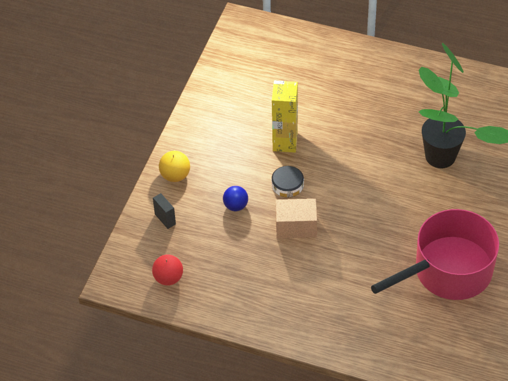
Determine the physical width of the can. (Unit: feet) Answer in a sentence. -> The true width of the can is 0.3 feet.
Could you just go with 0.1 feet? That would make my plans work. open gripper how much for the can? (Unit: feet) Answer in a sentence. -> The span of the can from edge to edge is 0.3 feet.
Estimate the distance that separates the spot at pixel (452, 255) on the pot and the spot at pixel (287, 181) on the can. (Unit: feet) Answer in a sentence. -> As the crow flies, the spot at pixel (452, 255) on the pot to the spot at pixel (287, 181) on the can is 1.5 feet.
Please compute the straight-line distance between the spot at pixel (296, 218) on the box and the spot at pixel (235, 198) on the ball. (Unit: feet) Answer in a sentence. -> Between the spot at pixel (296, 218) on the box and the spot at pixel (235, 198) on the ball, the distance is 0.6 feet.
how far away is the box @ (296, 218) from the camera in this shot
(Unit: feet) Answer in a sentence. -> Relative to the camera, the box @ (296, 218) sits at a depth of 12 feet.
